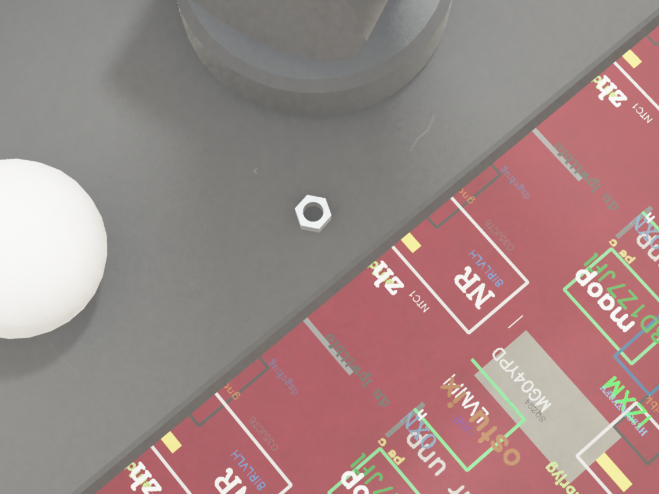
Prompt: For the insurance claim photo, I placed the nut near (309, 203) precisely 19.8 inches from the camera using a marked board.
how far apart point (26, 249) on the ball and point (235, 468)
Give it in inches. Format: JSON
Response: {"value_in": 42.4}

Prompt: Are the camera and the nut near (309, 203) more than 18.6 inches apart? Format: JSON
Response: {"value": true}

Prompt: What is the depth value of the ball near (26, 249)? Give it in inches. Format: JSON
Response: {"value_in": 17}

